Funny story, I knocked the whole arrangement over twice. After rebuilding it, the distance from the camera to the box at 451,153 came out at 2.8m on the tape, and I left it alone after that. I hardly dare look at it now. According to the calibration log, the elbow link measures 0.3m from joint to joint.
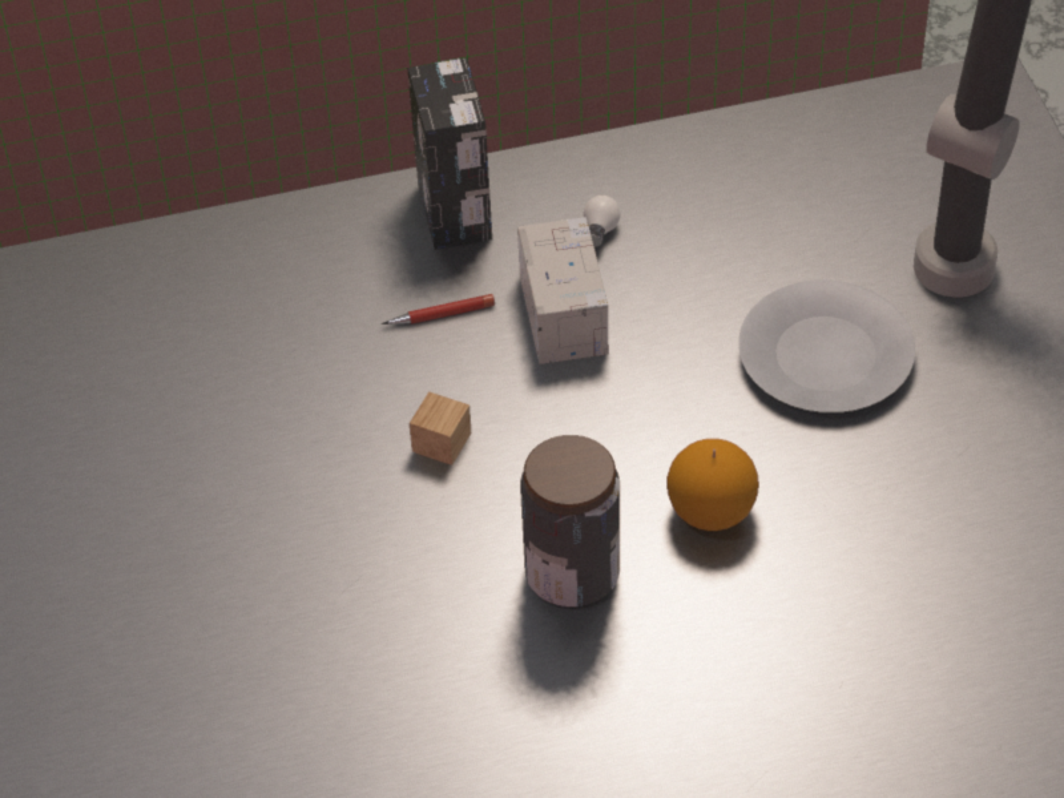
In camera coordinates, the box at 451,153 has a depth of 2.8m.
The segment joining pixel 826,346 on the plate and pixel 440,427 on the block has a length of 0.5m.
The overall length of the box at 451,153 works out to 0.2m.
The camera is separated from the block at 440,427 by 2.7m.
